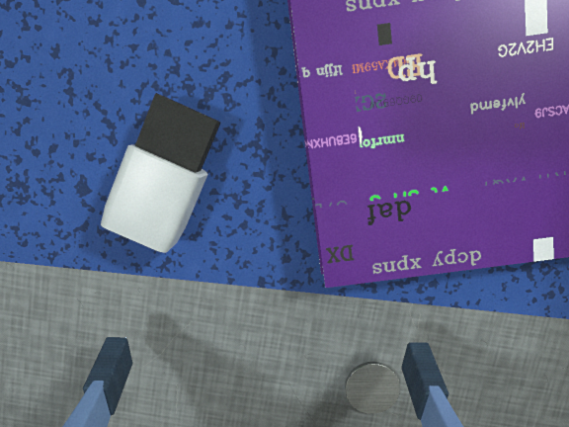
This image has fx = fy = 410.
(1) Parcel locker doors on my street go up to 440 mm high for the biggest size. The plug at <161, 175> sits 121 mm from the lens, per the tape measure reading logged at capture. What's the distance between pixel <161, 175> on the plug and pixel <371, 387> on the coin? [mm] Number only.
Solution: 105
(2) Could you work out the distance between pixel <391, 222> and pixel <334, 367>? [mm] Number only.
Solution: 60
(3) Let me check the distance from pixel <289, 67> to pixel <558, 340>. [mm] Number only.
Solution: 135
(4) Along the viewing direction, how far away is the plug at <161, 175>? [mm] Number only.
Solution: 121
